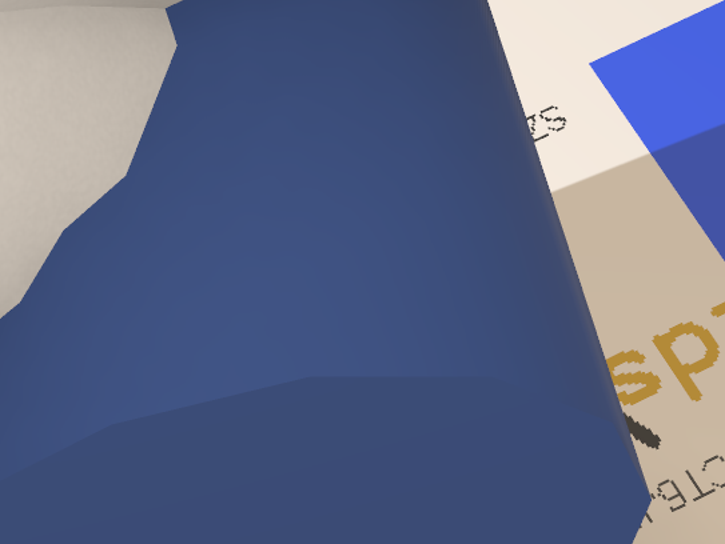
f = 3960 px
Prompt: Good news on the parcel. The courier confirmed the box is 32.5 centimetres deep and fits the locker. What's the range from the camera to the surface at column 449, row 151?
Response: roughly 49.4 centimetres

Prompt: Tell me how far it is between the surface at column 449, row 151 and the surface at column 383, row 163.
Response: roughly 1.2 centimetres

